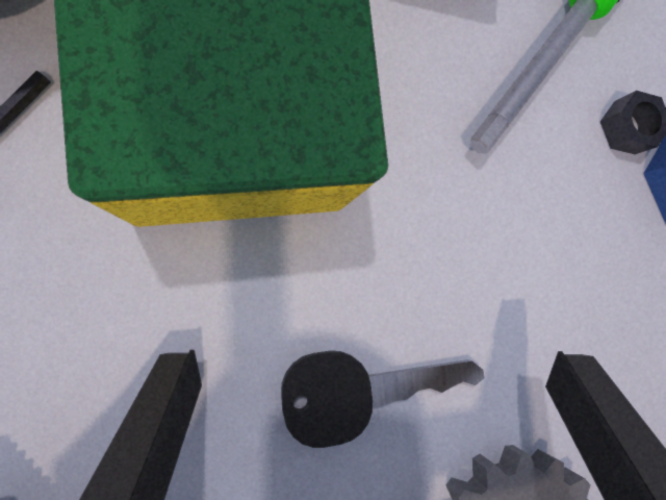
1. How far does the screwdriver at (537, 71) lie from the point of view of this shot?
Maybe 0.127 metres.
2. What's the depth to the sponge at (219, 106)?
I'd estimate 0.078 metres.
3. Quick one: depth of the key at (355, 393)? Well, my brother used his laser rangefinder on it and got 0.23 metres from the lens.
The depth is 0.23 metres.
